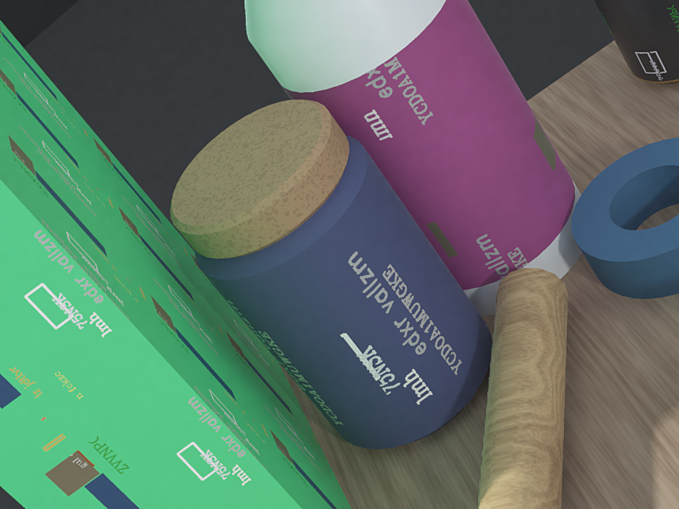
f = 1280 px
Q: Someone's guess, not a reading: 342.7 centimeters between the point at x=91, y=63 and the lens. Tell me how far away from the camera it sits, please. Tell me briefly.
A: Depth: 278.2 centimeters.
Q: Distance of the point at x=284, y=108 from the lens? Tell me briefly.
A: Looks like 42.4 centimeters.
